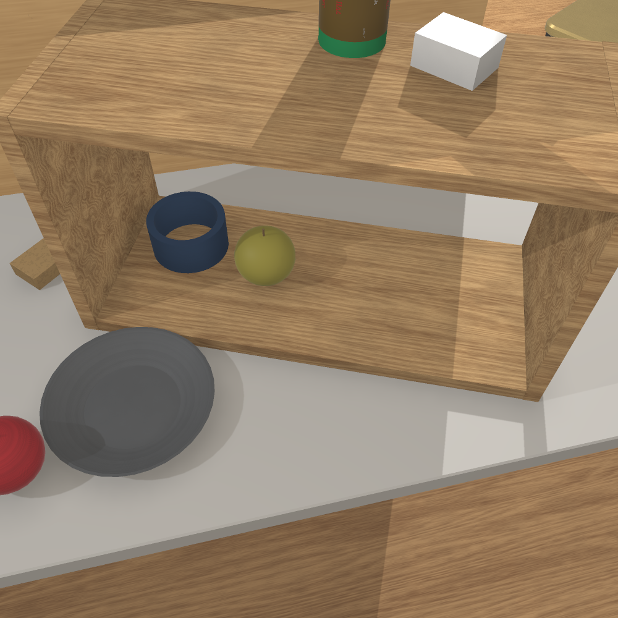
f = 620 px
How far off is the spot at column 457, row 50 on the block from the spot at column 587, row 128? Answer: approx. 0.122 m
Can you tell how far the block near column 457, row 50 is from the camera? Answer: approx. 0.513 m
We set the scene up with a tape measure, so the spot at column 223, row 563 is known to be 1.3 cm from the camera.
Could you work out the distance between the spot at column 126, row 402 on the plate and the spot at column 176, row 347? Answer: approx. 0.078 m
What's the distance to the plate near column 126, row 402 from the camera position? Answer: approx. 0.661 m
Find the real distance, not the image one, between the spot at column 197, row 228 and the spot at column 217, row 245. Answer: approx. 0.072 m
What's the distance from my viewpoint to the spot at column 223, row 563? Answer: 1.3 cm can't be right. It looks like about 1.259 m.
